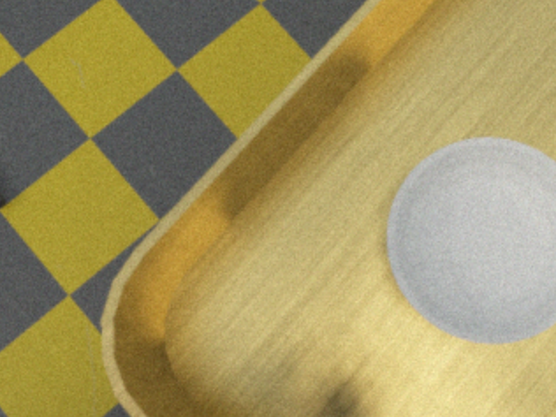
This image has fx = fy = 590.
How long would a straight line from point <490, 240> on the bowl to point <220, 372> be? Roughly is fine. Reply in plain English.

Point <490, 240> on the bowl and point <220, 372> are 4 inches apart.

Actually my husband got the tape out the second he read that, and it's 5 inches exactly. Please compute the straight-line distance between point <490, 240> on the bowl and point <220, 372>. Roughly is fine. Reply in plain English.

Taking depth into account, point <490, 240> on the bowl and point <220, 372> are 5 inches apart.

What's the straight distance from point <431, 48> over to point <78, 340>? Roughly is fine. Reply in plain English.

Taking depth into account, point <431, 48> and point <78, 340> are 8 inches apart.

